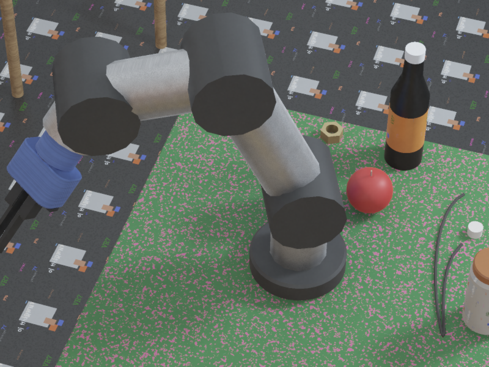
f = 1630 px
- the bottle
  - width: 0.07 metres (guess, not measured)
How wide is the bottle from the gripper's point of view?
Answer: 0.06 metres.
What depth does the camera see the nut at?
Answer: 2.59 metres.
